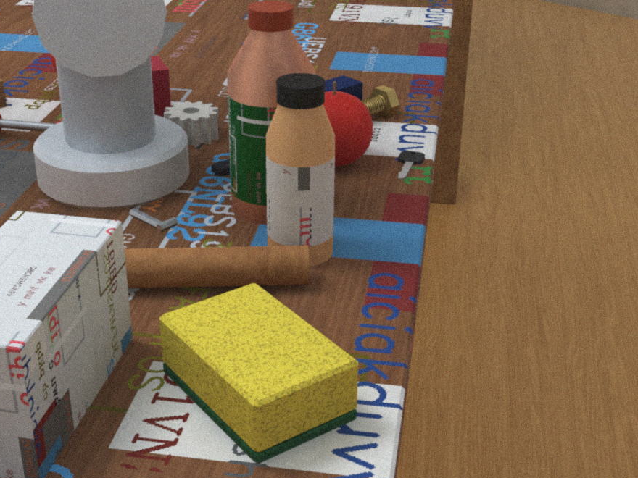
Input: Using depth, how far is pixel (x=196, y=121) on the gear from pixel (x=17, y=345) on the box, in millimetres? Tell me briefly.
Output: That's roughly 413 mm.
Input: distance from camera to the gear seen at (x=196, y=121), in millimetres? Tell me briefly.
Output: The depth is 821 mm.
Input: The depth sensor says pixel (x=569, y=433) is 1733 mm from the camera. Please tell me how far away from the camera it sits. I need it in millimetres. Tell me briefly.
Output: 1733 mm.
